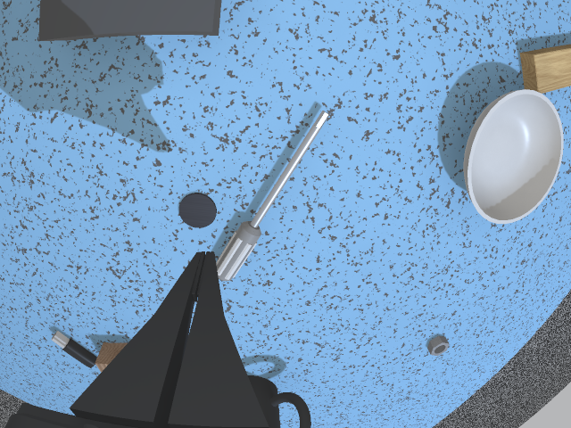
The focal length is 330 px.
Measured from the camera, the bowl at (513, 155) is 21 cm away.
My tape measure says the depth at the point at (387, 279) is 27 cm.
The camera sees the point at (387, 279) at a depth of 27 cm.
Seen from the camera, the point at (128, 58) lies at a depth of 17 cm.
